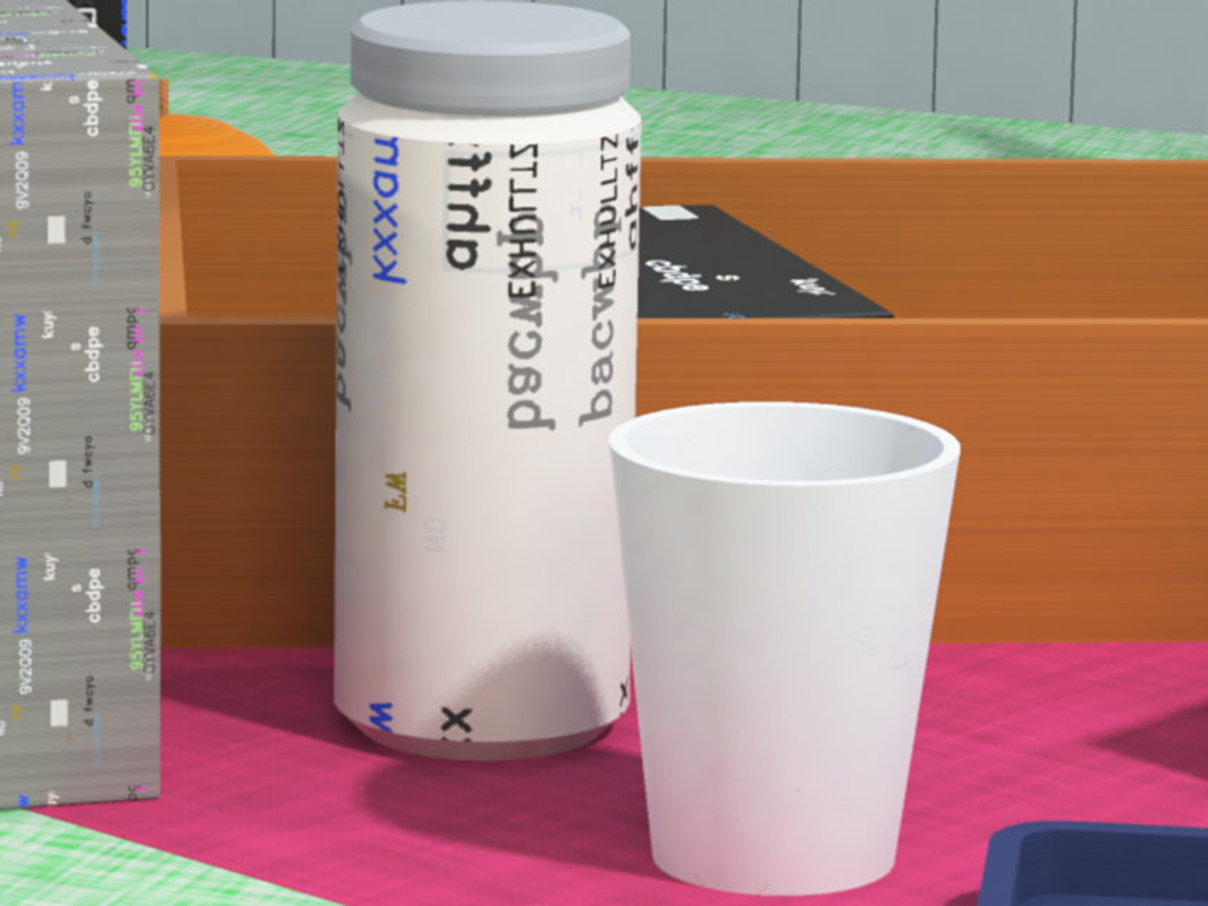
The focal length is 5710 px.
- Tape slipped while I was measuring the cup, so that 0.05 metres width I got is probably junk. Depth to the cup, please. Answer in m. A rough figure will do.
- about 1.11 metres
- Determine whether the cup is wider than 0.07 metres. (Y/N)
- N
